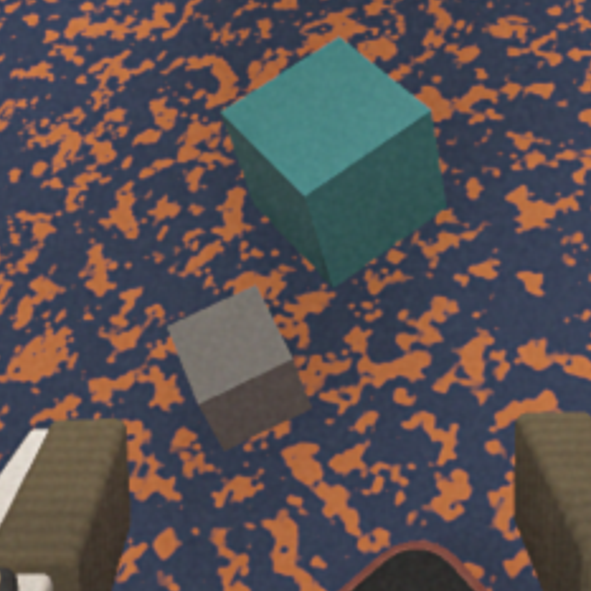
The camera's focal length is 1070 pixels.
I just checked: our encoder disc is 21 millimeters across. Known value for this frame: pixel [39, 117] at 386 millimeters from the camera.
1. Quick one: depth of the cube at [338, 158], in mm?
287
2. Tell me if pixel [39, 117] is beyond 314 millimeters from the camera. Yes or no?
yes
